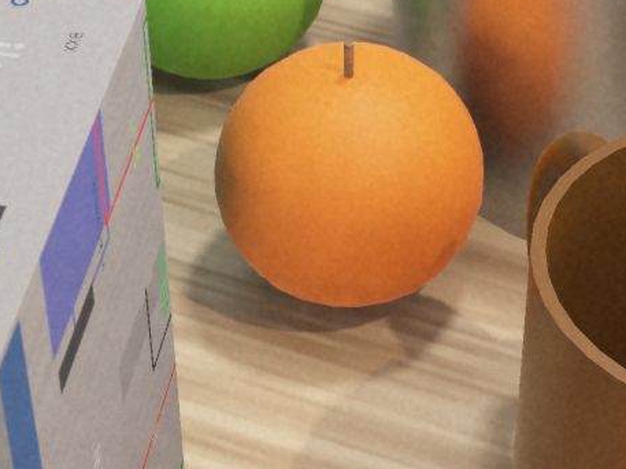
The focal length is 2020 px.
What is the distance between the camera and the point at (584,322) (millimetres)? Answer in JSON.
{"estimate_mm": 461}

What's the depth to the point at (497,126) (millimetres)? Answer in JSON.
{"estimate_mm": 545}

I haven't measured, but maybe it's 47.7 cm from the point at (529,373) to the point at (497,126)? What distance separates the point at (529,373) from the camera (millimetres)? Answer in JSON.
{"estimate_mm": 416}

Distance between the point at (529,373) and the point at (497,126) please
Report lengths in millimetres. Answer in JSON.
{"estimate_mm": 141}

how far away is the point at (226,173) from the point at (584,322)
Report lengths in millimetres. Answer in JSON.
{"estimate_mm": 109}

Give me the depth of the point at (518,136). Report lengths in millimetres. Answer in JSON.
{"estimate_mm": 541}

